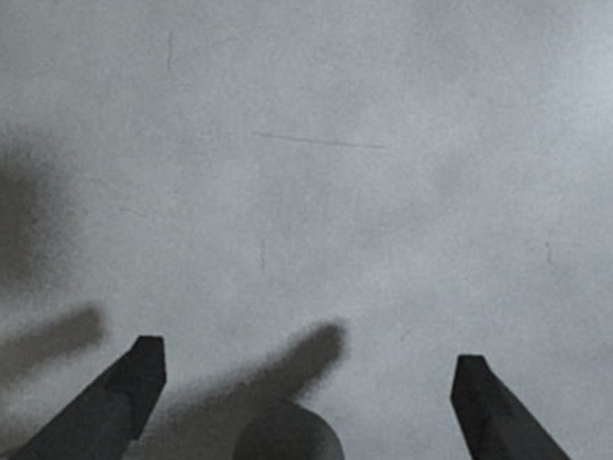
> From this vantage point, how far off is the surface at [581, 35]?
0.158m
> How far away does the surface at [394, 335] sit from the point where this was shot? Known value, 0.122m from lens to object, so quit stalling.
0.122m
